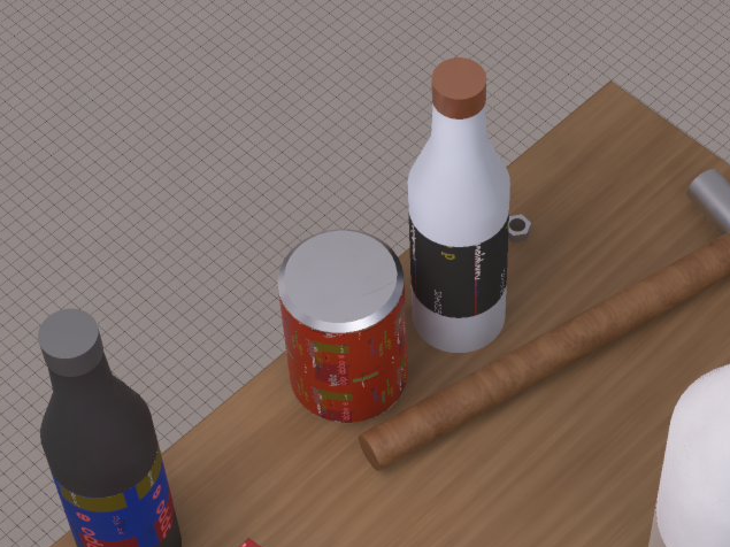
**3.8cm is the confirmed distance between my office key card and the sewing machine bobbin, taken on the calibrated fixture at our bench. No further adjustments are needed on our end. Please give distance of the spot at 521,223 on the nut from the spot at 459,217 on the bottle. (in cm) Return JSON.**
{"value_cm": 17.4}

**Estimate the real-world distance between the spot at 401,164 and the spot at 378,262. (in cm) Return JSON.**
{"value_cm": 115.9}

